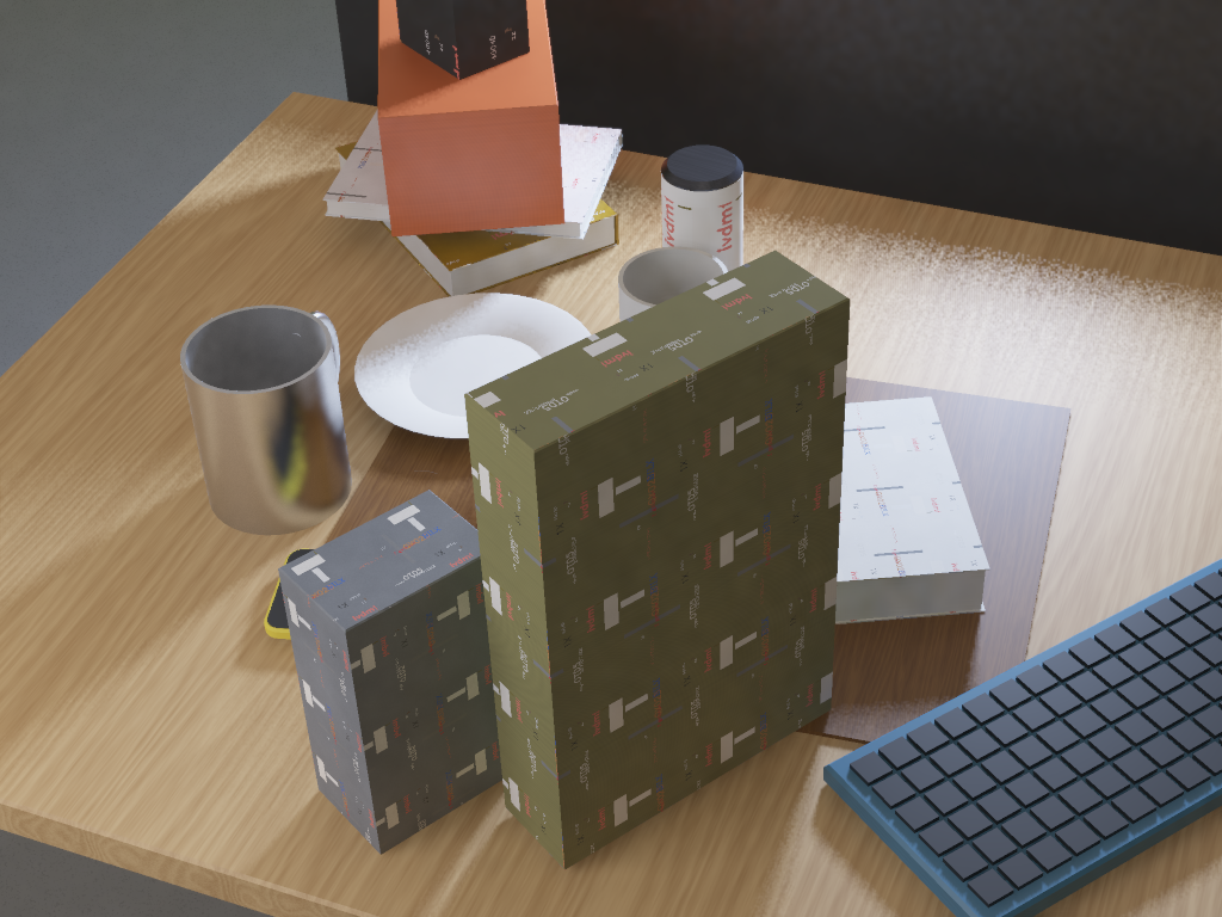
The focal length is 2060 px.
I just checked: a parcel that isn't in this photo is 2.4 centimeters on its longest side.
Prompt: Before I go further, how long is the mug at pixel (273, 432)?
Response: About 14 centimeters

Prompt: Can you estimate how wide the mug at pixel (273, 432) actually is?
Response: About 9 centimeters

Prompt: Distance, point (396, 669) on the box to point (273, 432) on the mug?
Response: About 26 centimeters

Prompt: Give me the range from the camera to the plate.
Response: About 139 centimeters

